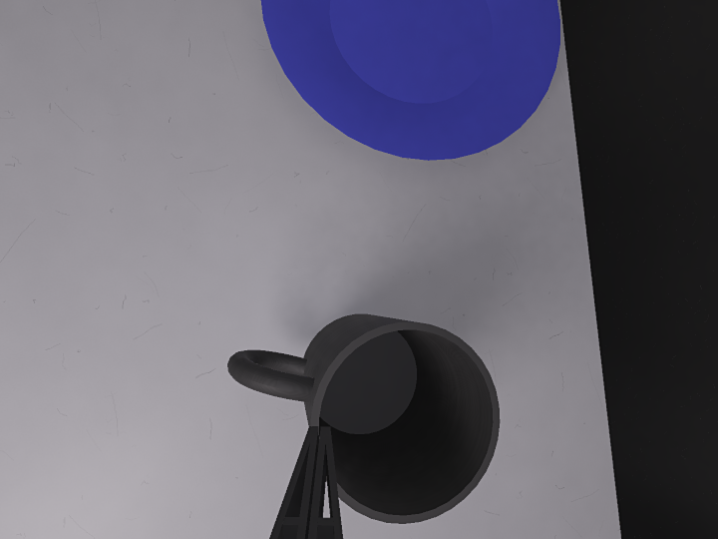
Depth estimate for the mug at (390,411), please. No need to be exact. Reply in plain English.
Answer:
About 25 centimetres from the camera.
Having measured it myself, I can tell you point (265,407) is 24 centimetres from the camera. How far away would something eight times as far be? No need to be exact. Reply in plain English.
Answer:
That comes to 192 centimetres.
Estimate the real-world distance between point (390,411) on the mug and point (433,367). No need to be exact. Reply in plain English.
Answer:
I get 5 centimetres.
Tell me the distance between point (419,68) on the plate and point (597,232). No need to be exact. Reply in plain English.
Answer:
I get 58 centimetres.
